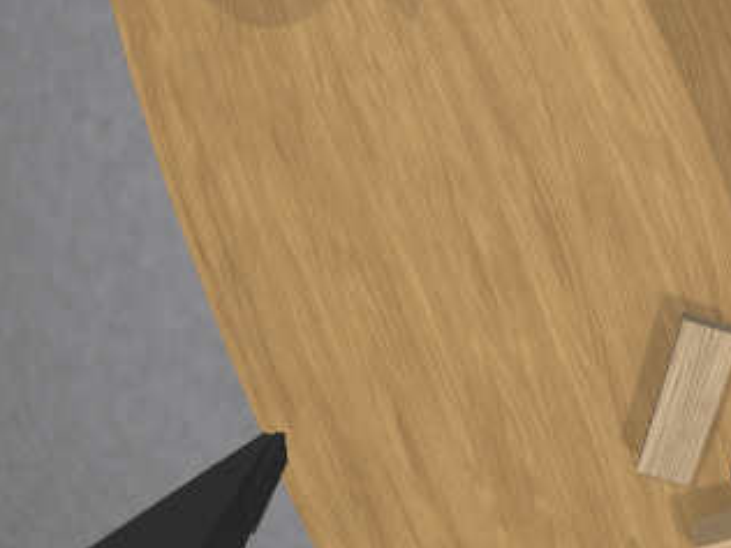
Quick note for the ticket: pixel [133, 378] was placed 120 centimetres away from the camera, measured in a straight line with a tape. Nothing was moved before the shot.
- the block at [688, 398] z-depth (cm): 24
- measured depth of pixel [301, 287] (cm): 33
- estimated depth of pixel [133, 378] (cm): 120
